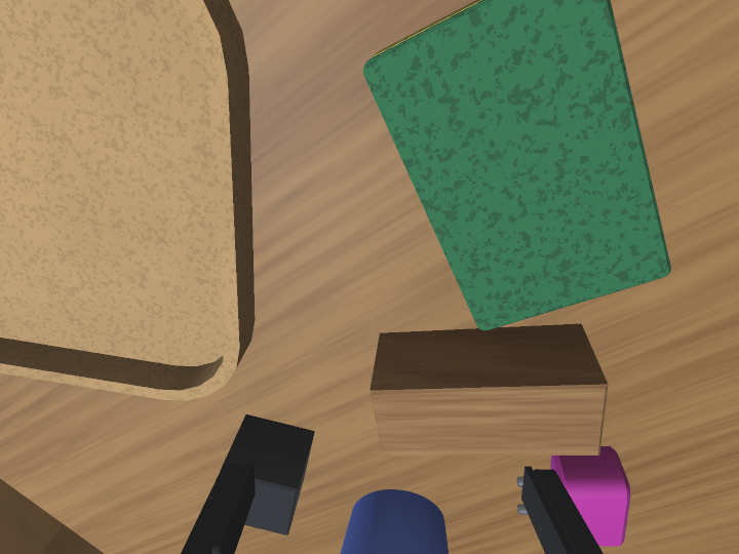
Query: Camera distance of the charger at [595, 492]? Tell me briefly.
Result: Approximately 196 millimetres.
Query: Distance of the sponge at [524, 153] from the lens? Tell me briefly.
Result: It's 132 millimetres away.
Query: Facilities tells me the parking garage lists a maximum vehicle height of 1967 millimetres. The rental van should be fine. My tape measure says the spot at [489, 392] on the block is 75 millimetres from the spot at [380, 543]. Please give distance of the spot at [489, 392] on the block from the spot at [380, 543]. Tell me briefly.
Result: You said it's 75 millimetres.
